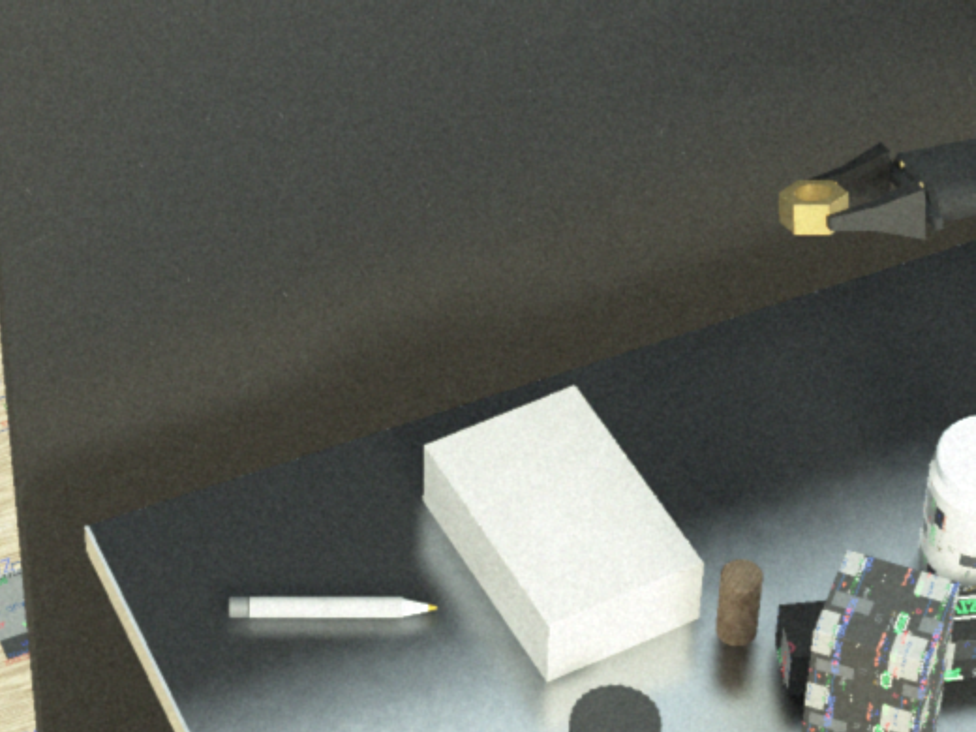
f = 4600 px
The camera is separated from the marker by 10 ft.
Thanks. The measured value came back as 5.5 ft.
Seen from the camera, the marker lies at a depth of 5.5 ft.
